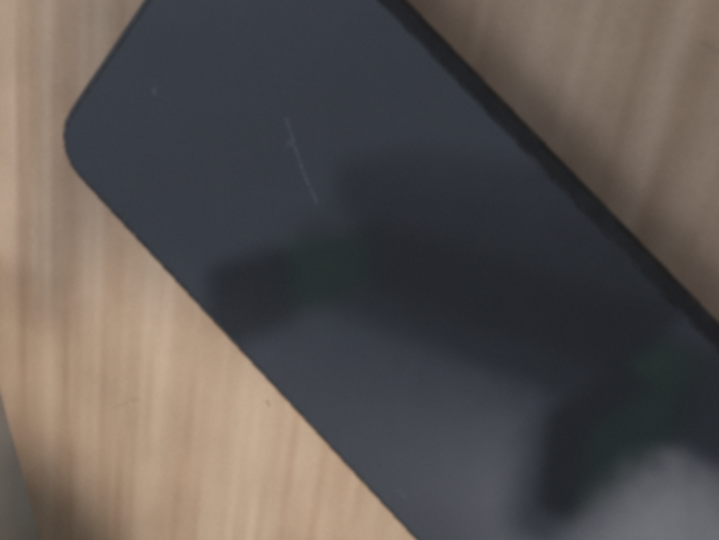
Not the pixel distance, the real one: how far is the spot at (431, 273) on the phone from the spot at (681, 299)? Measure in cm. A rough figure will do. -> 4 cm.
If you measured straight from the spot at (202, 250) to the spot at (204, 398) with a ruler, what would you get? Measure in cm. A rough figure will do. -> 4 cm.
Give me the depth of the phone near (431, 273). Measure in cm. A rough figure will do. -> 15 cm.
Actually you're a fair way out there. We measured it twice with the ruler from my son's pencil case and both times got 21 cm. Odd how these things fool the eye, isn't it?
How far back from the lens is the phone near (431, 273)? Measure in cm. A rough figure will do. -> 21 cm.
